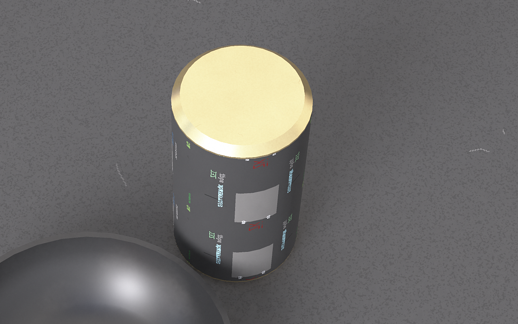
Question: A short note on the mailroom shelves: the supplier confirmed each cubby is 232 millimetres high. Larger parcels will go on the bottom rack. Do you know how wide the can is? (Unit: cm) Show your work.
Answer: Distance from the camera ≈ 64.3 cm
Edge pixels: (172, 164), (305, 162)
Span in pixels = √((305 − 172)² + (164 − 162)²) = 133 px
Focal length ≈ 1340 px
True span = distance from the camera × span in pixels ÷ focal length = 64.3 × 133 ÷ 1340 = 6.4 cm
